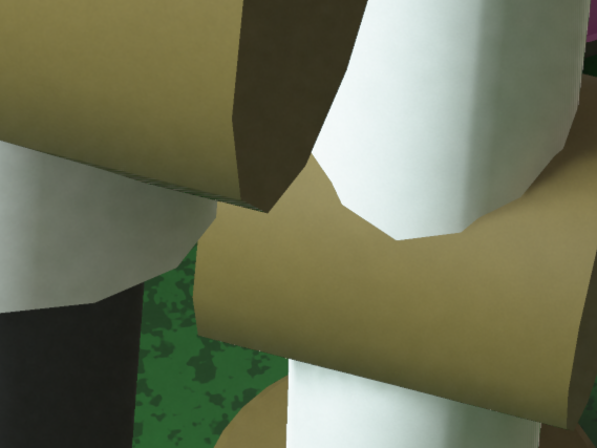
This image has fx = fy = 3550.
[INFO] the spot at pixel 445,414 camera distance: 108 cm
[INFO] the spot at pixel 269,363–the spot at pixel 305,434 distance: 14 cm
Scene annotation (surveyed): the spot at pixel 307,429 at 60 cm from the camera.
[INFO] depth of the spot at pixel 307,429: 60 cm
